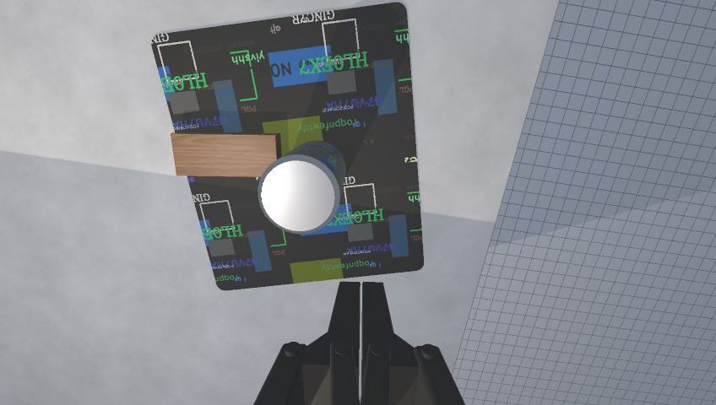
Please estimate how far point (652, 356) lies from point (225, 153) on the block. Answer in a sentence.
The Euclidean distance from point (225, 153) on the block to point (652, 356) measures 214.1 cm.

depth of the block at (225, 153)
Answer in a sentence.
The distance between the lens and the block at (225, 153) is 34.6 cm.

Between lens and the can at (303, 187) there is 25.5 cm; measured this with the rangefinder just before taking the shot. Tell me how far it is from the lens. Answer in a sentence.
The camera is separated from the can at (303, 187) by 25.5 cm.

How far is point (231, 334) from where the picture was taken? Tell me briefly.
The depth of point (231, 334) is 44.2 cm.

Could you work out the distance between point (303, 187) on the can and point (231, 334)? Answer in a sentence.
Measured point to point, point (303, 187) on the can and point (231, 334) are 29.7 cm apart.

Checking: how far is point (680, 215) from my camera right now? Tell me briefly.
The distance between the lens and point (680, 215) is 136.9 cm.

